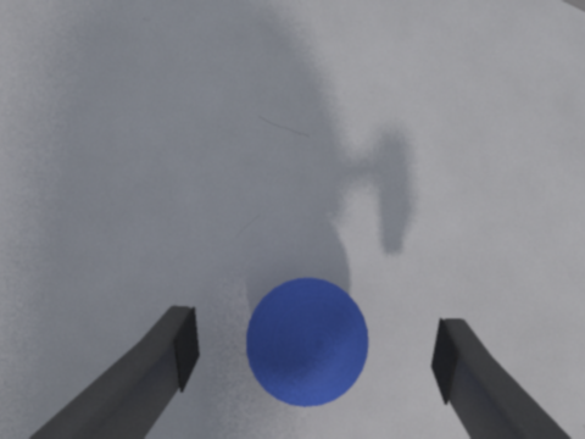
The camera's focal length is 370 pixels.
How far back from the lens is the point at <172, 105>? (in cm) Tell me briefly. The z-distance from the camera to the point at <172, 105> is 16.7 centimetres.
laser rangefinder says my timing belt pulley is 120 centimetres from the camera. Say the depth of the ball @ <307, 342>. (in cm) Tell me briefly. Along the camera's viewing axis, the ball @ <307, 342> is 10.9 centimetres out.
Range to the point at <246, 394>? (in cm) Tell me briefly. Along the camera's viewing axis, the point at <246, 394> is 14.3 centimetres out.
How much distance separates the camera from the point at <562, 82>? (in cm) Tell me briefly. Relative to the camera, the point at <562, 82> sits at a depth of 20.1 centimetres.
